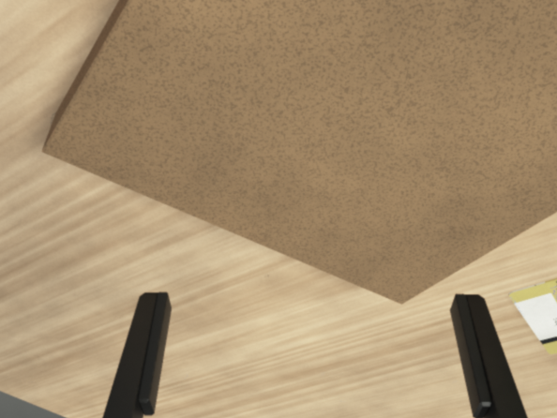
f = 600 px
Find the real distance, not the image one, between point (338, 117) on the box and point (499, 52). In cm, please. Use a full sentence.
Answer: In the real scene, point (338, 117) on the box and point (499, 52) are separated by 5.3cm, point to point.
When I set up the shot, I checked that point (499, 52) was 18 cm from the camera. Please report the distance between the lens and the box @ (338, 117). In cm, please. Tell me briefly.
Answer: The depth of the box @ (338, 117) is 20cm.
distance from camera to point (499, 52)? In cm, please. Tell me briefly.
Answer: Point (499, 52) has a depth from the camera of 18cm.
